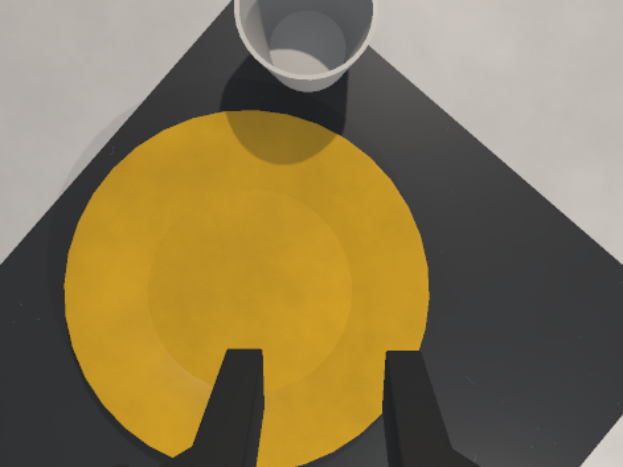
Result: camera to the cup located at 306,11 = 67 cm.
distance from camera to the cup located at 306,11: 67 cm.
